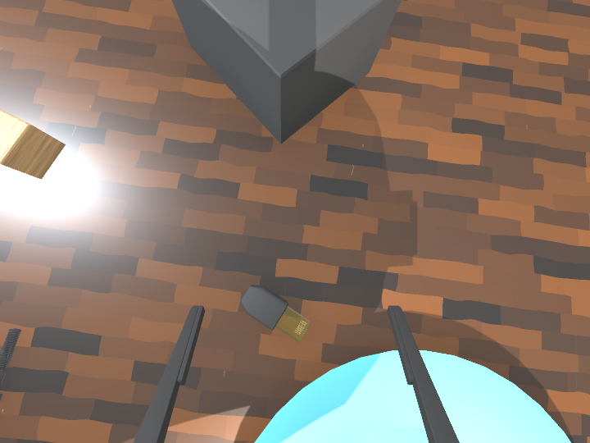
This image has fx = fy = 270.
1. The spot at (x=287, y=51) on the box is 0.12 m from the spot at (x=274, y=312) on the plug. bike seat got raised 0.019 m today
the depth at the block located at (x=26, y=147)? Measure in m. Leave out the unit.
0.144
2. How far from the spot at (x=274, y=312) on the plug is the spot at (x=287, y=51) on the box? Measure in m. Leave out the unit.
0.12
